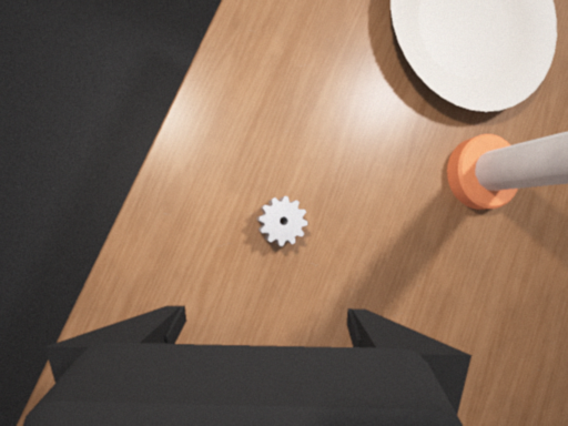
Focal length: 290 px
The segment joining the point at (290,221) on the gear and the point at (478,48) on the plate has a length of 331 millimeters.
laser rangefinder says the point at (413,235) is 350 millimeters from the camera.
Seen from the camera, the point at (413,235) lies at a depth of 350 millimeters.
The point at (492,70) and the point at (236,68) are 321 millimeters apart.
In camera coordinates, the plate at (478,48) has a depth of 371 millimeters.
